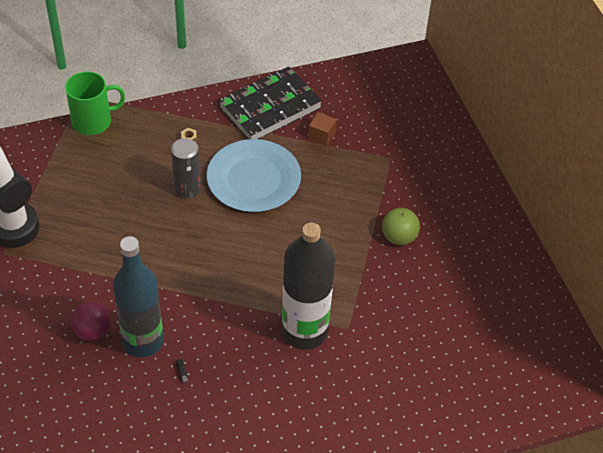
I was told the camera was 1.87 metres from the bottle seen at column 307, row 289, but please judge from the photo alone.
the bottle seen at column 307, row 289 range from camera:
1.98 metres
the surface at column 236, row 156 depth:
2.41 metres
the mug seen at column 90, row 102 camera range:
2.36 metres
